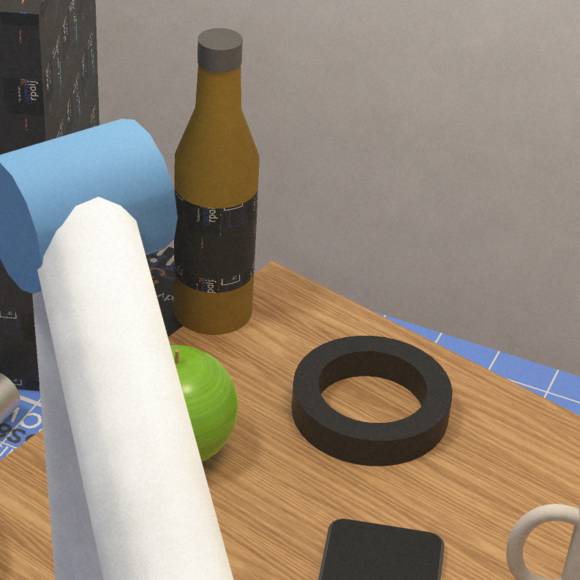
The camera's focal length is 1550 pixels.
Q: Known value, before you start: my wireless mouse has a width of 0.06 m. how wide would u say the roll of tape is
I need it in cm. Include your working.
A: Distance ≈ 107.2 cm
Opposite edges: (293, 393), (450, 408)
Size in the image = √((450 - 293)² + (408 - 393)²) = 158 px
Actual size = distance · size in the image / focal length = 107.2 · 158 / 1550 = 10.9 cm
